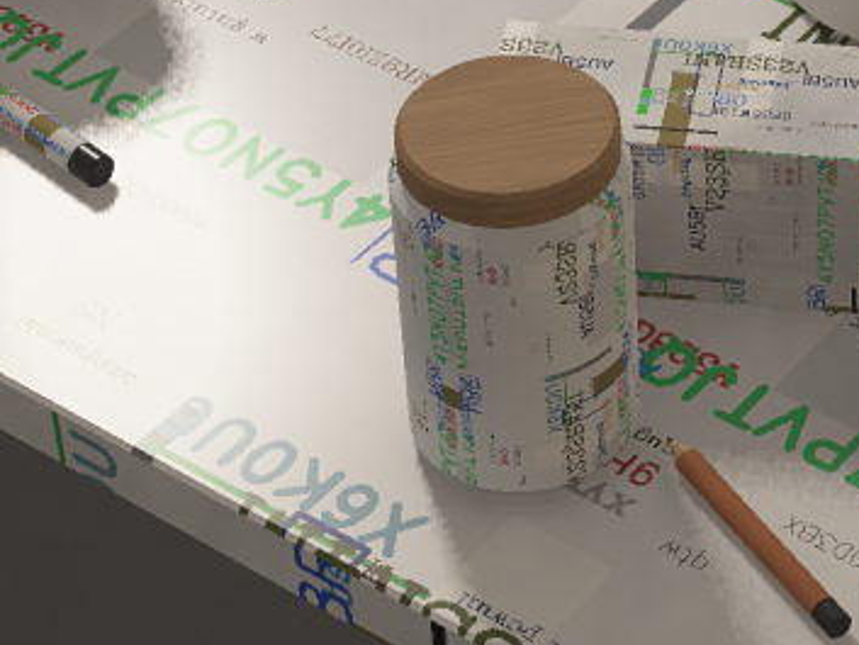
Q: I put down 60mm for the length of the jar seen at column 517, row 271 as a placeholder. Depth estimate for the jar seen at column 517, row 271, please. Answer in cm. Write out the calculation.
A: True size ≈ 14.8 cm
Opposite edges: (504, 54), (523, 490)
Apparent size = √((523 − 504)² + (490 − 54)²) = 436 px
Focal length ≈ 3530 px
Distance from the camera = focal length × true size ÷ apparent size = 3530 × 14.8 ÷ 436 = 119.8 cm
